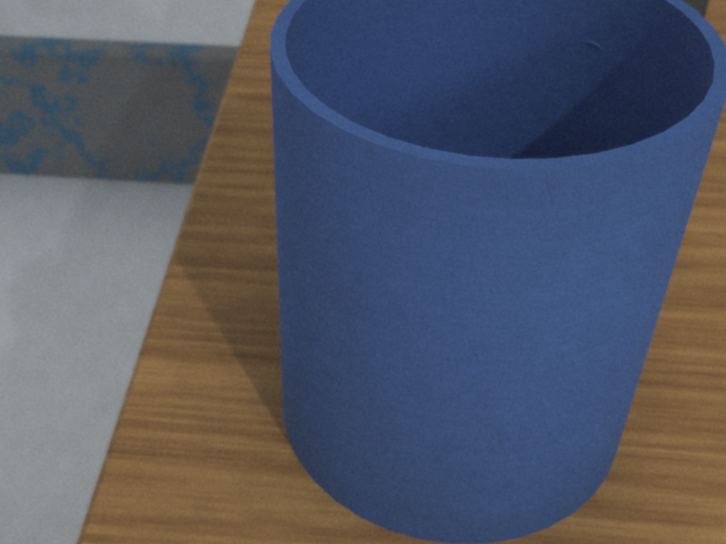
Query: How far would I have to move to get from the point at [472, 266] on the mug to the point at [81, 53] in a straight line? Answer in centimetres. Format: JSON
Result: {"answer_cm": 132.9}
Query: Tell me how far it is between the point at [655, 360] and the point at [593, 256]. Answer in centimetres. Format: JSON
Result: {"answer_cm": 11.1}
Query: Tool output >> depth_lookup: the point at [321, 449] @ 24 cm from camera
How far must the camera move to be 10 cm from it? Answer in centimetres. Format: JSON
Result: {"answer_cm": 14}
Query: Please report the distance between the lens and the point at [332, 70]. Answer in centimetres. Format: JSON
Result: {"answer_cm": 23.6}
